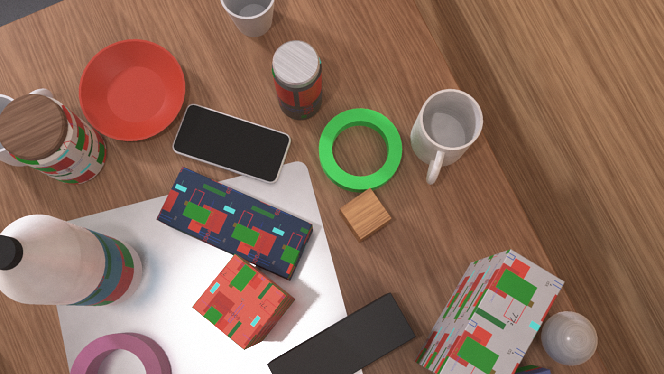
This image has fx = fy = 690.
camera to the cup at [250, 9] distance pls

Estimated at 968 millimetres.

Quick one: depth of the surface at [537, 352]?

It's 891 millimetres away.

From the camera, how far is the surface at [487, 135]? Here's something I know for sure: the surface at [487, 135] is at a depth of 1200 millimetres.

1200 millimetres, as you mentioned.

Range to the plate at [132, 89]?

The camera is 967 millimetres from the plate at [132, 89].

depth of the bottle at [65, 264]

It's 675 millimetres away.

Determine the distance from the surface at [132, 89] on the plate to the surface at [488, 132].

I get 598 millimetres.

